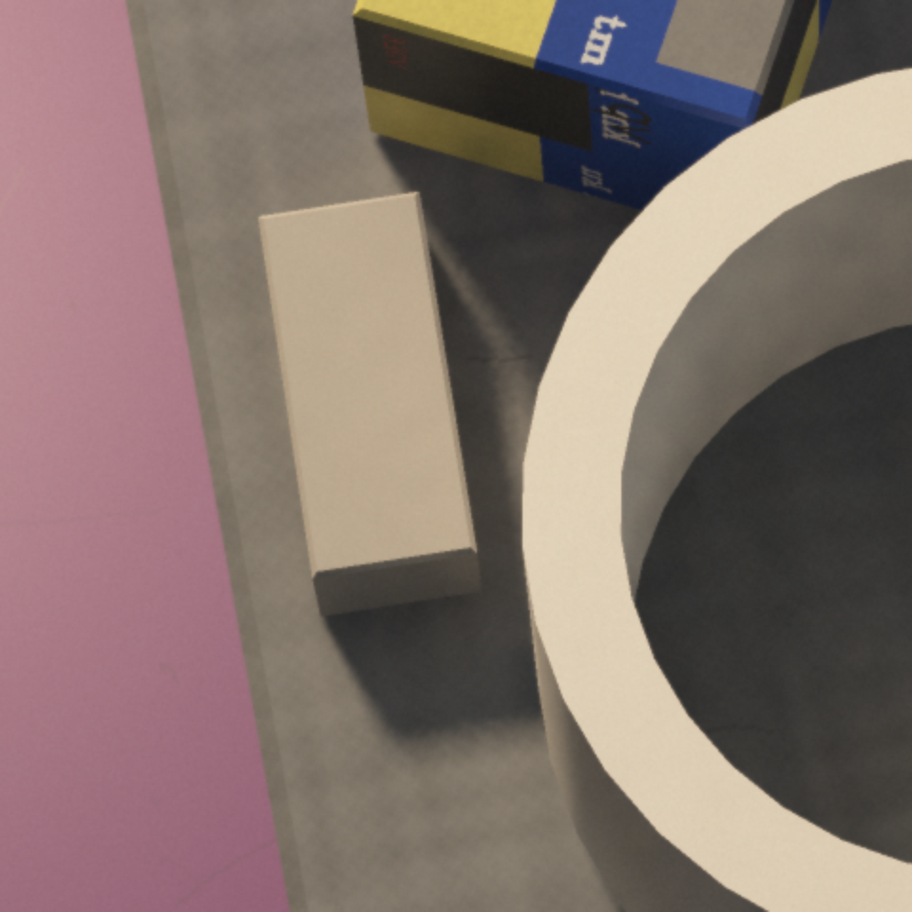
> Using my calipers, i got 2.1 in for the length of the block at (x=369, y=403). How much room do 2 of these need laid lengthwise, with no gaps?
4.2 in
